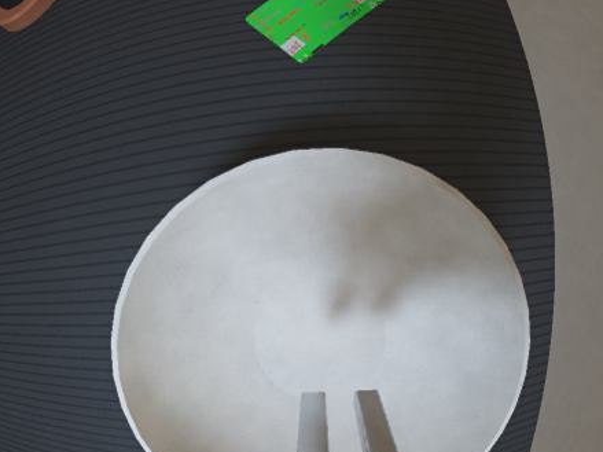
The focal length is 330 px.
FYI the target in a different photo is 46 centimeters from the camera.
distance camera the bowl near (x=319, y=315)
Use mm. 188
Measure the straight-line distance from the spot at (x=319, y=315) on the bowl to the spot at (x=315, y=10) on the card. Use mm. 199
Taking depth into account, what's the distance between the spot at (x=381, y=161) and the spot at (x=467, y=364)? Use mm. 124
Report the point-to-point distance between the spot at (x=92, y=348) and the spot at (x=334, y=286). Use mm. 175
